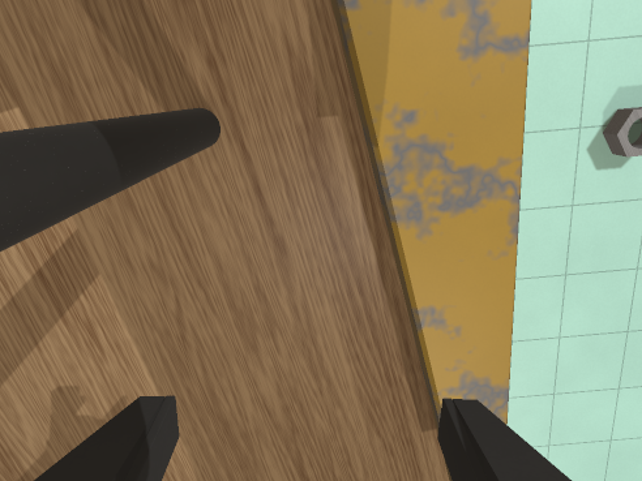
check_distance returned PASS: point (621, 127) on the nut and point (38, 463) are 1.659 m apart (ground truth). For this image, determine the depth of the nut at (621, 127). 0.151 m
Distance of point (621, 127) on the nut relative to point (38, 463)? 1.659 m
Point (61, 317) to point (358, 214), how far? 0.822 m
